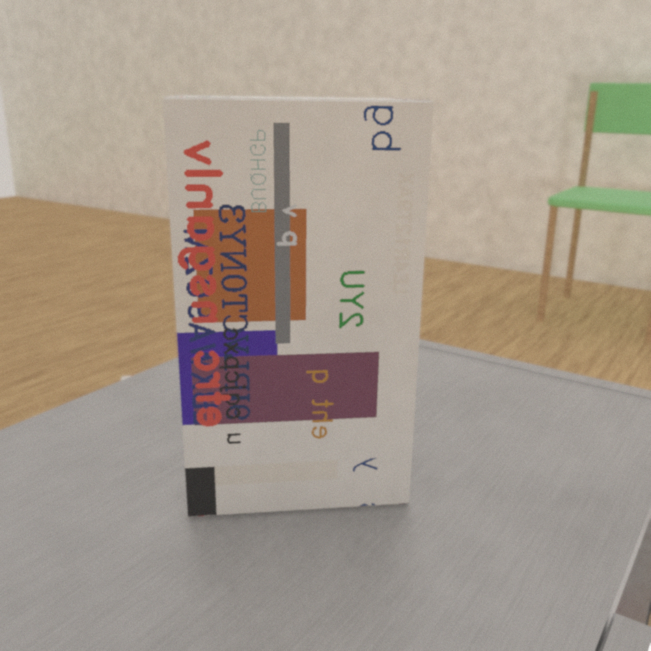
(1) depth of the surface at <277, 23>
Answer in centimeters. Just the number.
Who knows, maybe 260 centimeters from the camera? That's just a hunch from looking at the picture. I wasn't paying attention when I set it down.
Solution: 365.5
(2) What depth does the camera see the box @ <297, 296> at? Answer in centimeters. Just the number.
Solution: 25.4
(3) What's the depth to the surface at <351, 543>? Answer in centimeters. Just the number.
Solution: 26.4
